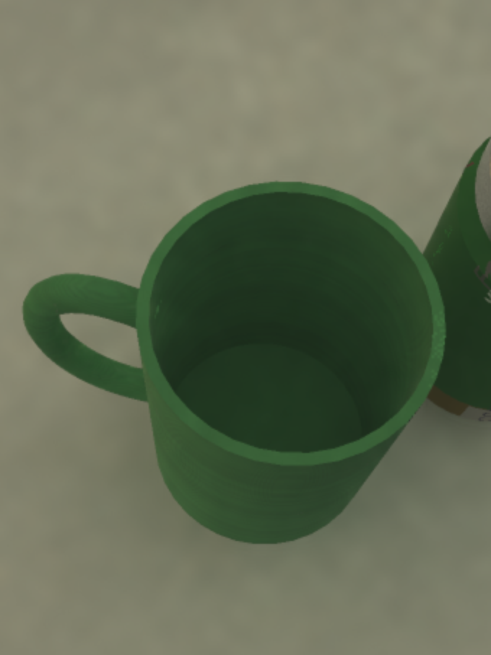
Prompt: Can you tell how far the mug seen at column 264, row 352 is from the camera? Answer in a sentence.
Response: The distance from the camera to the mug seen at column 264, row 352 is 293 millimetres.

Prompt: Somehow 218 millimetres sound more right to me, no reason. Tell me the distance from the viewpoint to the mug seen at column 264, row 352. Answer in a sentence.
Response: The scene depth at the mug seen at column 264, row 352 is 293 millimetres.

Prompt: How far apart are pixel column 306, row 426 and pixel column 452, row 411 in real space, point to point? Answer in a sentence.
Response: The 3D distance between pixel column 306, row 426 and pixel column 452, row 411 comes to 50 millimetres.

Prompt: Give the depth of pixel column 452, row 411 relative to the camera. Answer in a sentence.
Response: The z-distance from the camera to pixel column 452, row 411 is 283 millimetres.

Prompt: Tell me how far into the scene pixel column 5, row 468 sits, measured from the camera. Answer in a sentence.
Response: The z-distance from the camera to pixel column 5, row 468 is 274 millimetres.

